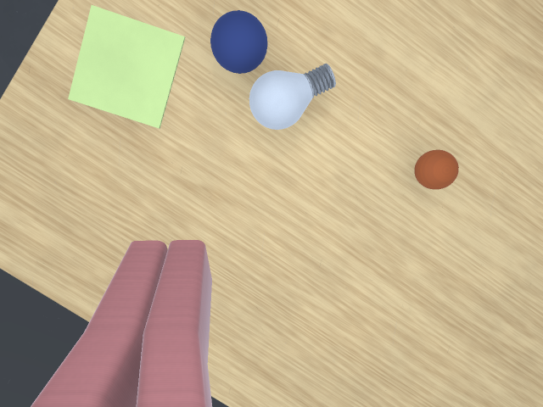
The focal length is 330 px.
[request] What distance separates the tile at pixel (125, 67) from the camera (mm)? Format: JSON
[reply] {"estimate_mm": 353}
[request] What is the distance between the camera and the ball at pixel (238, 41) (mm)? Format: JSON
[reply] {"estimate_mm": 303}
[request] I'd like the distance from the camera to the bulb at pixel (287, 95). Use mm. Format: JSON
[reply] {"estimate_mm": 308}
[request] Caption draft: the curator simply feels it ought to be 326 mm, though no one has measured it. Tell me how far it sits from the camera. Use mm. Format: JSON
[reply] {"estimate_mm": 308}
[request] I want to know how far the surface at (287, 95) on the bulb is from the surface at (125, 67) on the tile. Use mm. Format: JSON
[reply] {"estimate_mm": 182}
